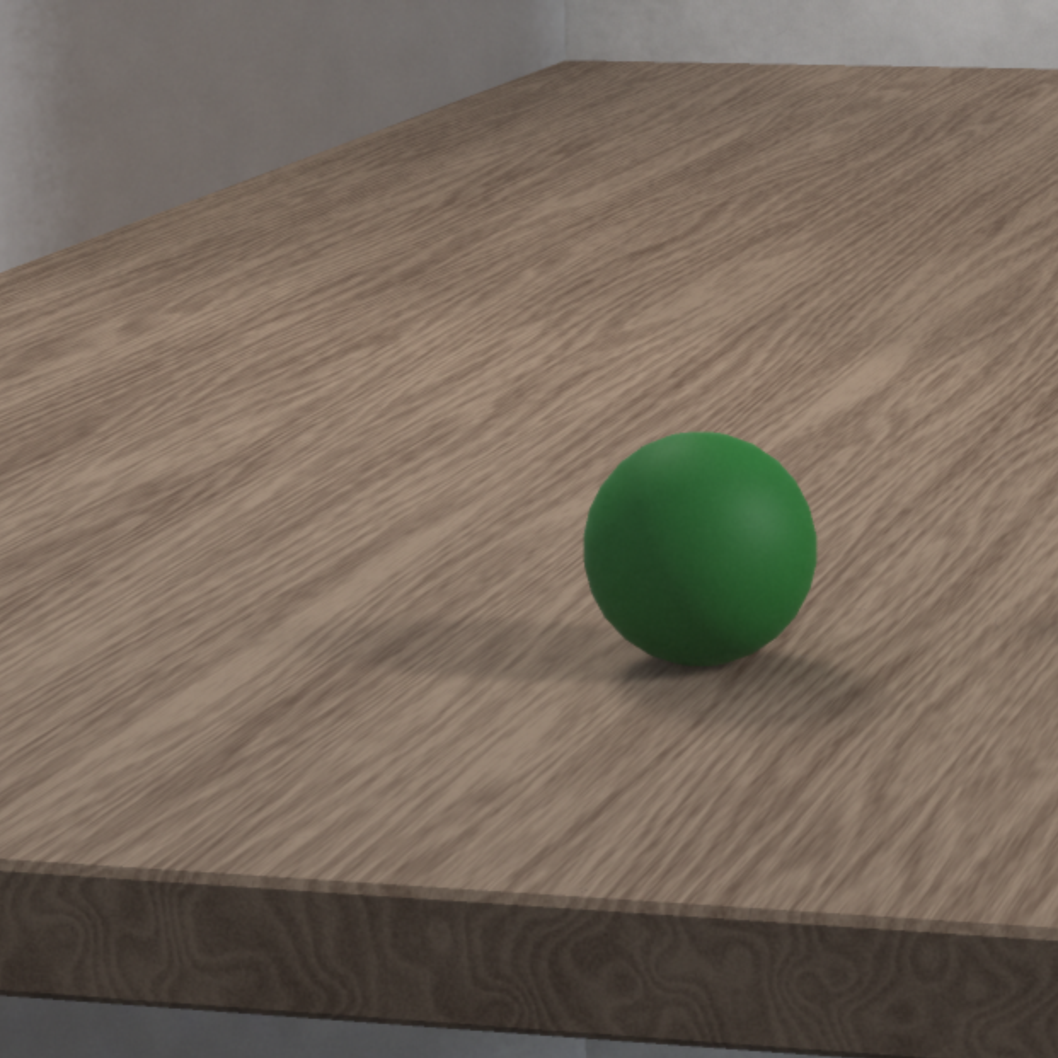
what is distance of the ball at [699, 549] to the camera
Roughly 103.6 centimeters.

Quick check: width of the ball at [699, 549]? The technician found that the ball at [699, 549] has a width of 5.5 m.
5.5 m can't be right. It looks like about 5.5 centimeters.

